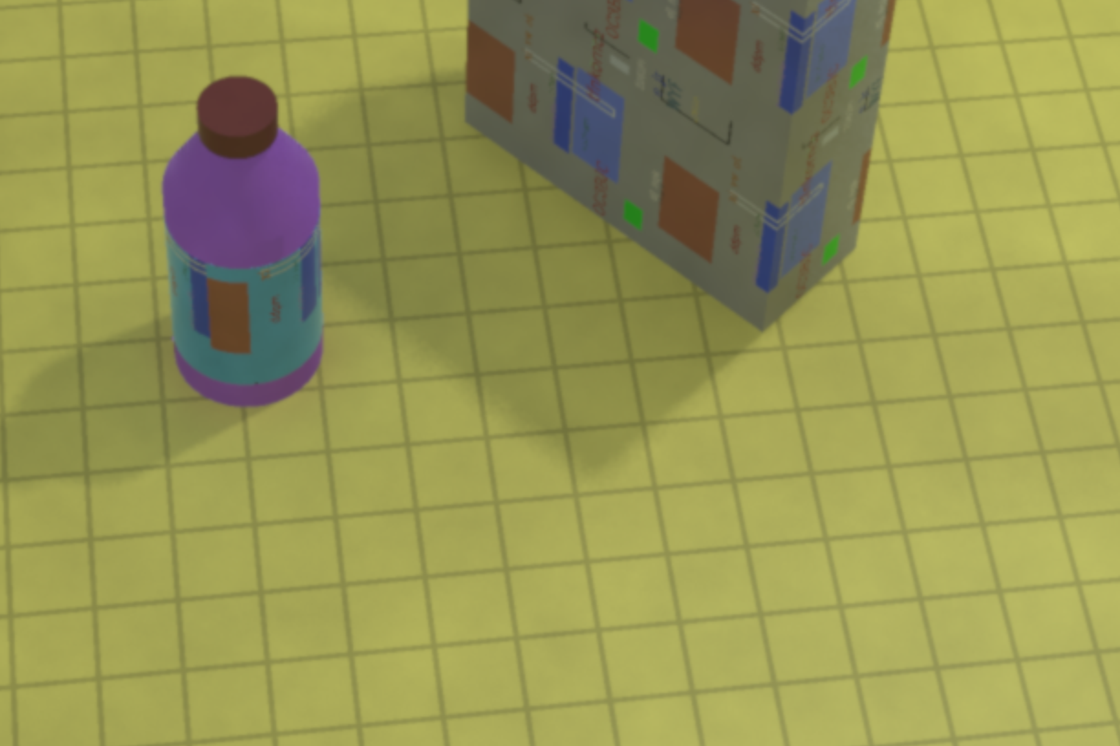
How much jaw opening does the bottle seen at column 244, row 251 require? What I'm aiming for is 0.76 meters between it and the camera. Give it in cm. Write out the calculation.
Distance ≈ 132.5 cm
Edges: (168, 243), (319, 239)
Apparent size = √((319 - 168)² + (243 - 239)²) = 151 px
Focal length ≈ 3490 px
True size = distance × apparent size / focal length = 132.5 × 151 / 3490 = 5.7 cm
